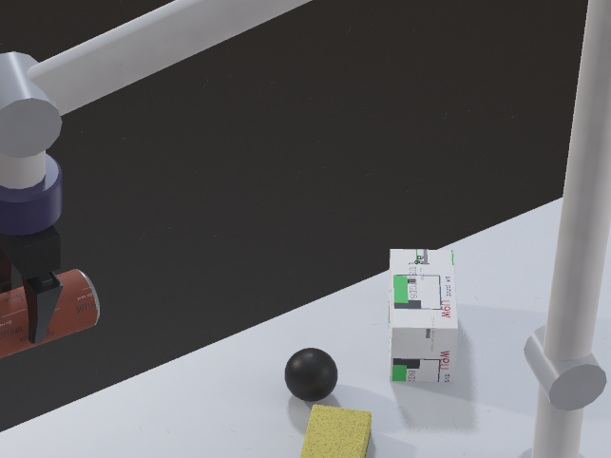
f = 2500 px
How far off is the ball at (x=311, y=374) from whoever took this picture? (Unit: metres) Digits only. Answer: 2.6
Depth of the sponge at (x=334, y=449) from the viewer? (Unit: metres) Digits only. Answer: 2.6
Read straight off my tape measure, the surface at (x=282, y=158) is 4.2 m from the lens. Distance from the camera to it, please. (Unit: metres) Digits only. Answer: 4.2
